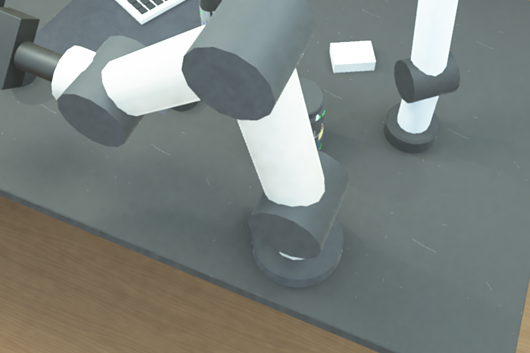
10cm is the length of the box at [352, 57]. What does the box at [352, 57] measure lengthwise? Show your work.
Actual span ≈ 10.0 cm, as given
So the length is 10.0 cm.
